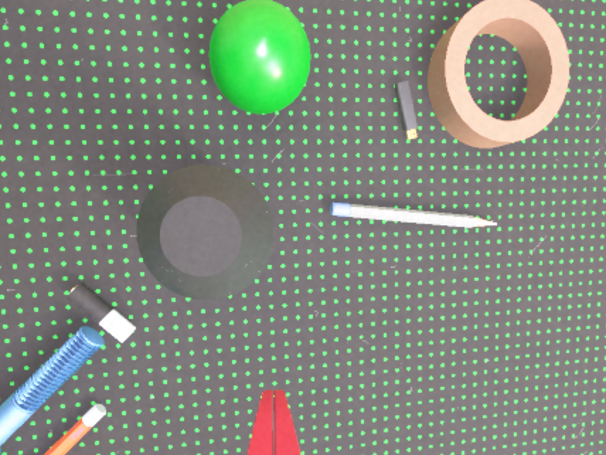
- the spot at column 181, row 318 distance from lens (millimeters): 272
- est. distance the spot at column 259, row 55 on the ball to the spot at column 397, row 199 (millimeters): 156
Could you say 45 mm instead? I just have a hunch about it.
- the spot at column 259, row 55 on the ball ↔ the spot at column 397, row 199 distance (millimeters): 156
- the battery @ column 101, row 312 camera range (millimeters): 247
